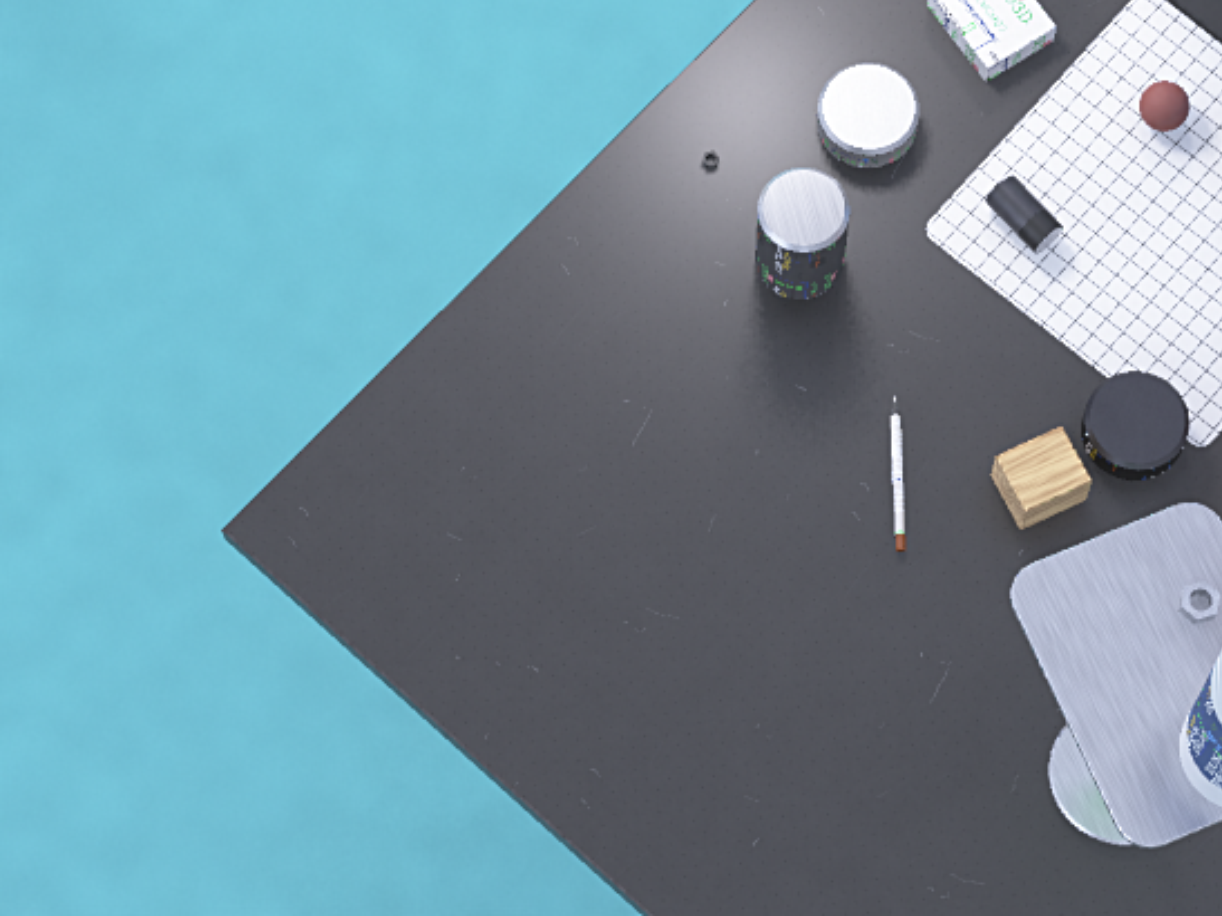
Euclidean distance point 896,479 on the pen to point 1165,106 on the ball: 0.39 meters
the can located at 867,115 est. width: 0.08 meters
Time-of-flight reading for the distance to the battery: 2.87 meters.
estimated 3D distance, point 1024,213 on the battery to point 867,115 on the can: 0.16 meters
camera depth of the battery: 2.87 meters
